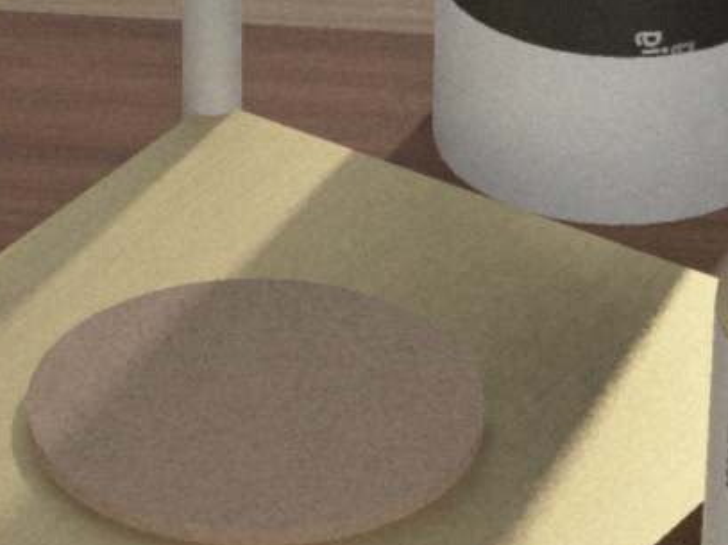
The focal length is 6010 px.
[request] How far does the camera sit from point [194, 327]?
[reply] ~46.5 inches.
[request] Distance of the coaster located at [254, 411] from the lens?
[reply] ~45.5 inches.
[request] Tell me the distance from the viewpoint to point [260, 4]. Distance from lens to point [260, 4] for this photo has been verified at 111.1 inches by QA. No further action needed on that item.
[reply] 111.1 inches.
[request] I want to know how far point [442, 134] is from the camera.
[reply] ~49.8 inches.
